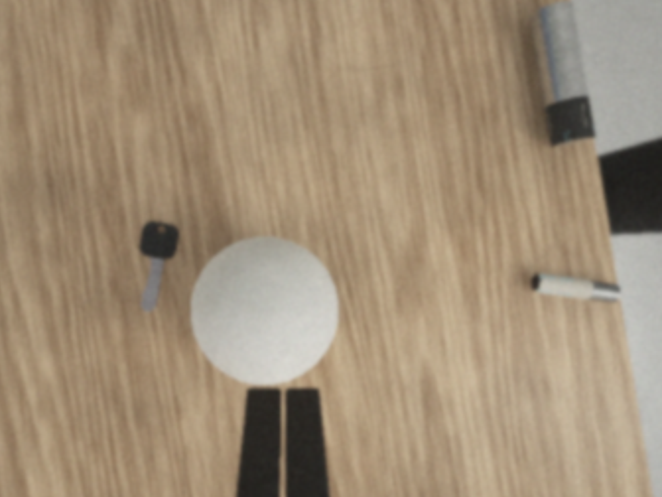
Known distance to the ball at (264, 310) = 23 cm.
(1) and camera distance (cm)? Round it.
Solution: 23 cm.
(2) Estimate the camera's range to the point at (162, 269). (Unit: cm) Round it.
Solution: Depth: 30 cm.
